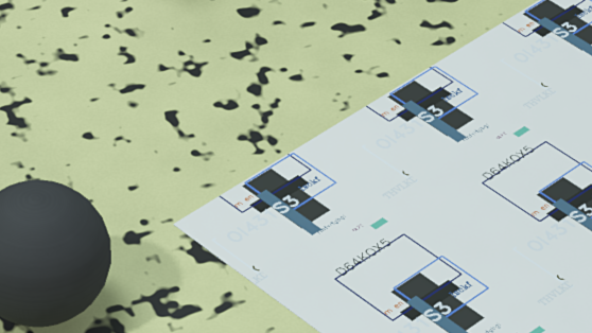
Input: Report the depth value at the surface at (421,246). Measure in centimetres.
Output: The depth of the surface at (421,246) is 83.1 cm.
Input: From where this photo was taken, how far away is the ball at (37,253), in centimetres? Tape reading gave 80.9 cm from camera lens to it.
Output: The z-distance from the camera to the ball at (37,253) is 80.9 cm.
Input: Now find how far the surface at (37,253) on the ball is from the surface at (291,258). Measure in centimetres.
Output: From the surface at (37,253) on the ball to the surface at (291,258) it is 9.4 cm.
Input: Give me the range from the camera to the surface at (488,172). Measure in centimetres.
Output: The depth of the surface at (488,172) is 90 cm.
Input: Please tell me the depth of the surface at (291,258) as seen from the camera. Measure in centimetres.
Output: The distance between the lens and the surface at (291,258) is 86.6 cm.
